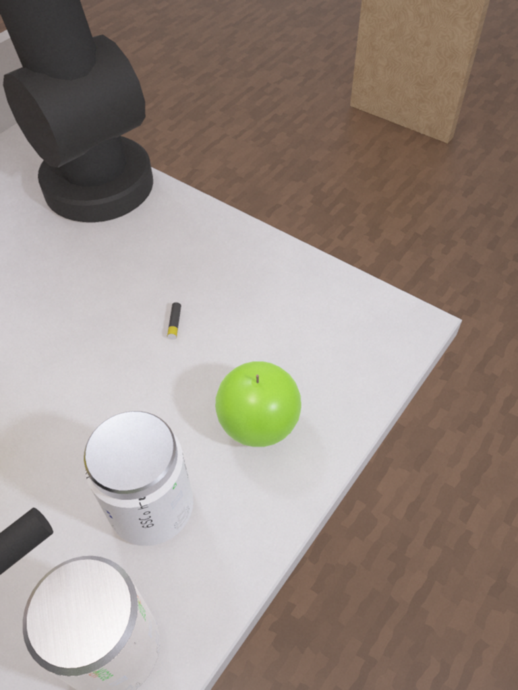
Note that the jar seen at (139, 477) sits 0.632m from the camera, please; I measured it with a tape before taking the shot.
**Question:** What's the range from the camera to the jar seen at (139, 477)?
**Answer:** 0.632m

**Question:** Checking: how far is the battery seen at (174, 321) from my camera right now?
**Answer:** ~0.923m

